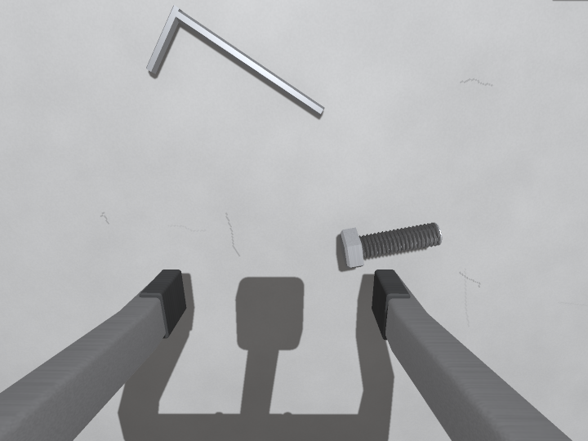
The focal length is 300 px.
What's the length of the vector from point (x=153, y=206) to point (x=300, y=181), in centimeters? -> ~6.3cm.
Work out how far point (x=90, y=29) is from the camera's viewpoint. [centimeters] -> ~10.9cm.
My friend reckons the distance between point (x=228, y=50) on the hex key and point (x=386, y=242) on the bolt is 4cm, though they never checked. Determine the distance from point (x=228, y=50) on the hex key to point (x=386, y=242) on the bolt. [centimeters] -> ~9.4cm.
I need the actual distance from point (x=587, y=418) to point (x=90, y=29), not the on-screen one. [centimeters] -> ~29.8cm.
